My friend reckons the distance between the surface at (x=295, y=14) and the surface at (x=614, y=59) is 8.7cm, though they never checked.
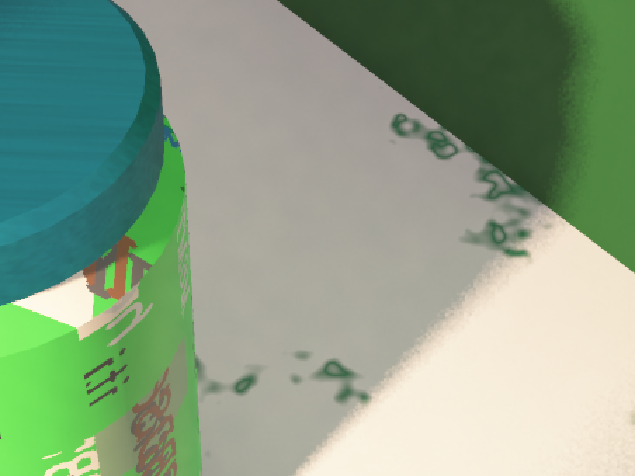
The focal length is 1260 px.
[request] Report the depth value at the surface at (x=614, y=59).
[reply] 28cm
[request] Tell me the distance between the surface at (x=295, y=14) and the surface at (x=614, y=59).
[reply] 11.8cm
